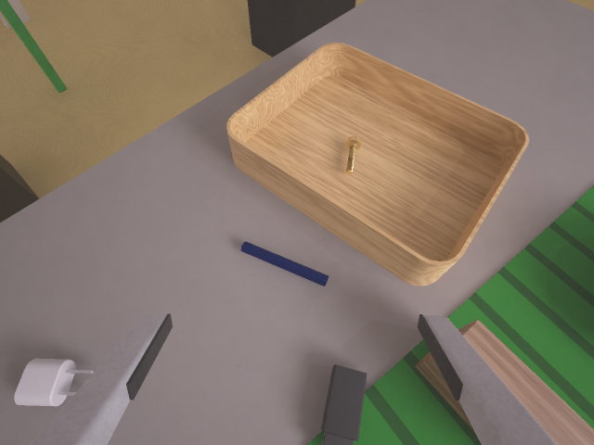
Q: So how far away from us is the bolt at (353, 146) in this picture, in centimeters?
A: 31.5 centimetres
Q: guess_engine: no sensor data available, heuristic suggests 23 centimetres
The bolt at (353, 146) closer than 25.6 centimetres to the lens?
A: Nope
